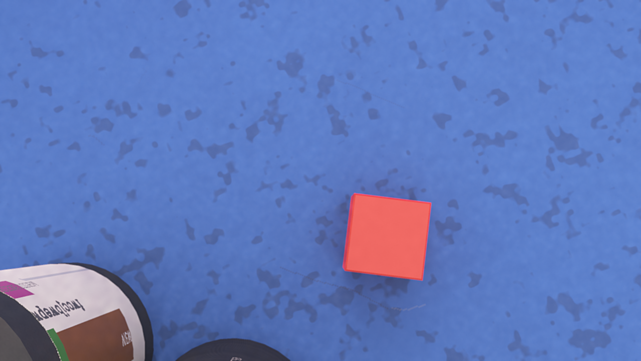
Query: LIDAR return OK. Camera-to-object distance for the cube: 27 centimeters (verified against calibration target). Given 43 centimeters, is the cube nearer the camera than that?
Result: Yes
